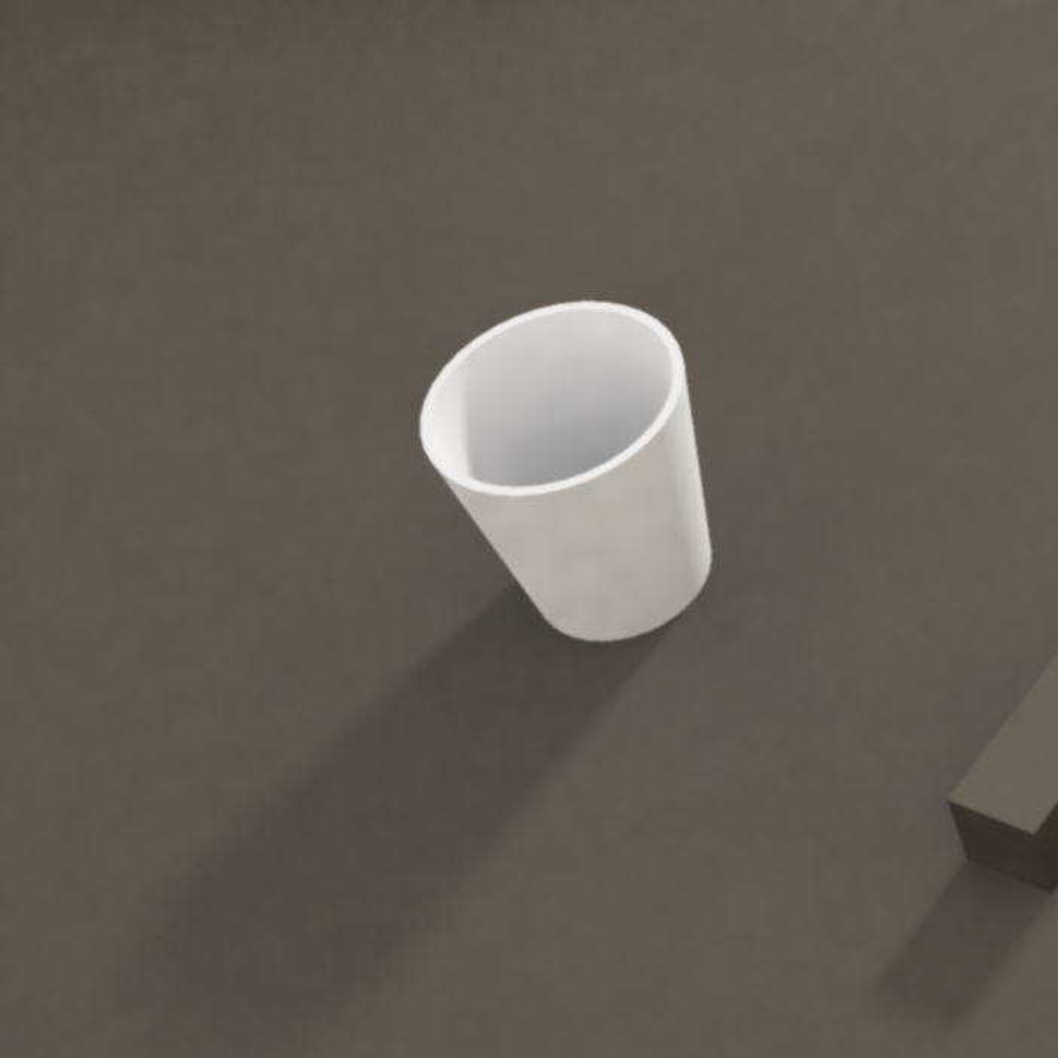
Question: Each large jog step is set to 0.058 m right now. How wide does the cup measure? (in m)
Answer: 0.074 m.

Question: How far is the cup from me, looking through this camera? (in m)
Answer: 1.069 m.

